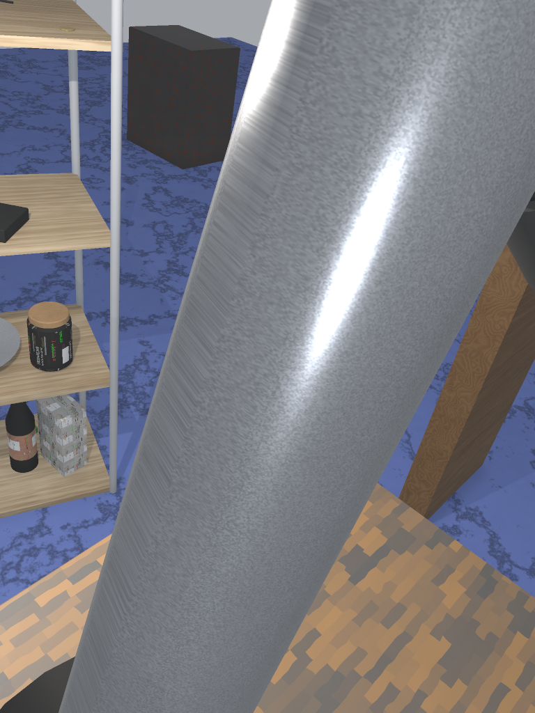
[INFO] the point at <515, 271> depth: 1.128m
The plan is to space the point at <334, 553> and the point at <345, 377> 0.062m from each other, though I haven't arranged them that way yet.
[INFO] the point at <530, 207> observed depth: 0.25m
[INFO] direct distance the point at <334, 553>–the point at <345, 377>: 0.06m
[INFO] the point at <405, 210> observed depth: 0.108m
